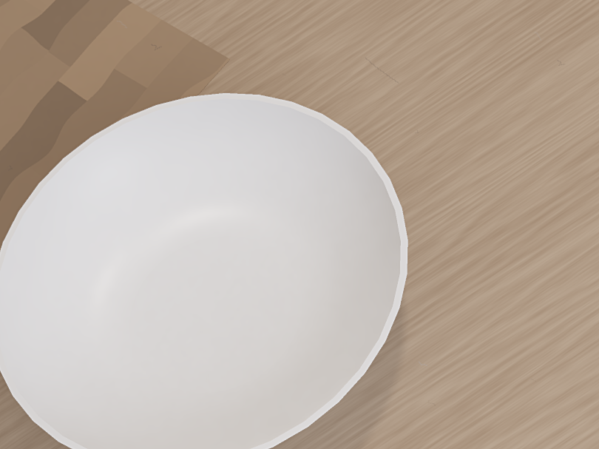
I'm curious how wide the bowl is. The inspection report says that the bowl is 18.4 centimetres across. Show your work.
Actual size ≈ 18.4 cm (as stated)
There's nothing to calculate: the width is 18.4 cm.
